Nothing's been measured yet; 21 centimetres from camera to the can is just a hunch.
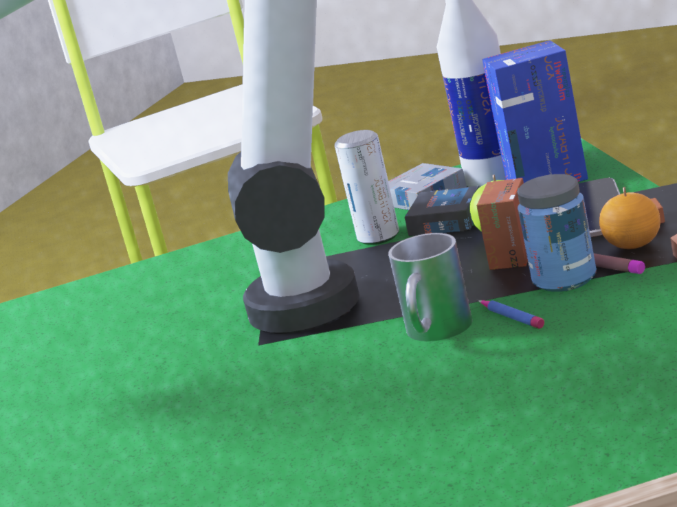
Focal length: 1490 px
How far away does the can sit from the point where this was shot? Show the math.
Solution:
Real size ≈ 5.1 cm
Edge pixels: (346, 192), (388, 182)
Apparent size = √((388 - 346)² + (192 - 182)²) = 43 px
Depth = focal length · real size / apparent size = 1490 · 5.1 / 43 = 176.7 cm
